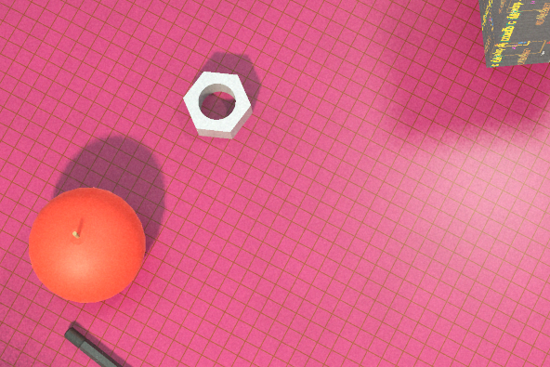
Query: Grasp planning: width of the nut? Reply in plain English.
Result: Roughly 3.7 centimetres.
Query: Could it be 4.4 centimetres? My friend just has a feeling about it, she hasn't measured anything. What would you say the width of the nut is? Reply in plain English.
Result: Something like 3.7 centimetres.
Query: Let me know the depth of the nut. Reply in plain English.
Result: Close to 92.5 centimetres.
